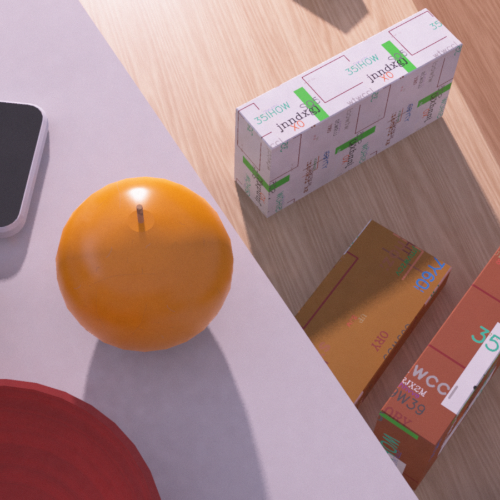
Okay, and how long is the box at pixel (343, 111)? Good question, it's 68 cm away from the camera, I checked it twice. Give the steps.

Depth = 68.0 cm, as given
Endpoints: (234, 173), (460, 41)
Span in pixels = √((460 − 234)² + (173 − 41)²) = 262 px
Focal length ≈ 1090 px
Real span = depth × span in pixels / focal length = 68.0 × 262 / 1090 = 16.3 cm
